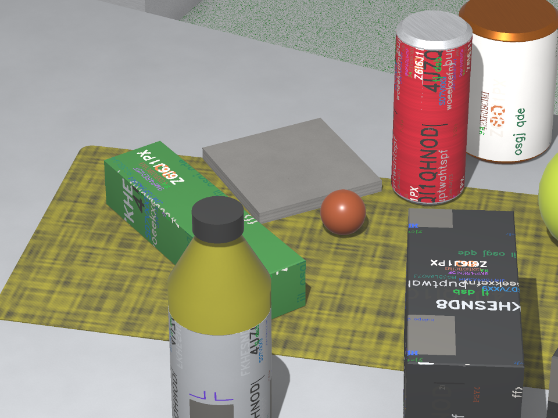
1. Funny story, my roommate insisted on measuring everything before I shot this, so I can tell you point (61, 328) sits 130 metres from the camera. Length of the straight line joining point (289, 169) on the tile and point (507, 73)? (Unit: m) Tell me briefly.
Just about 0.17 metres.
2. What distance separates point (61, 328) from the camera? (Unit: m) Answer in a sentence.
That 130 metres doesn't fit this picture. I'd estimate 1.4 metres.
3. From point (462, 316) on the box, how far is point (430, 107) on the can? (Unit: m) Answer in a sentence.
I get 0.26 metres.
